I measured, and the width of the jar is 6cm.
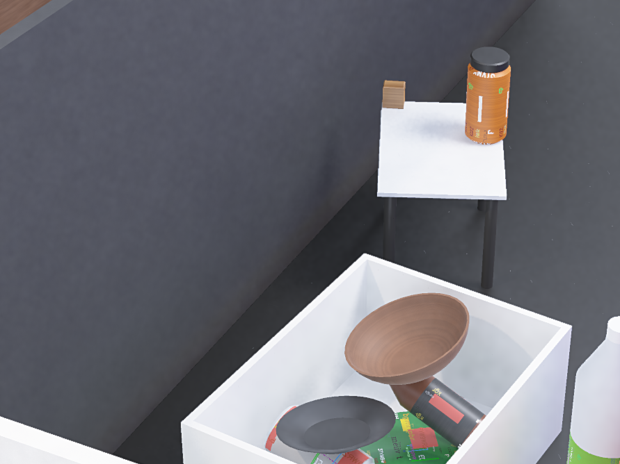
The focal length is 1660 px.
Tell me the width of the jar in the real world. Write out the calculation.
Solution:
Actual size ~ 6.0 cm (as stated)
So the width is 6.0 cm.
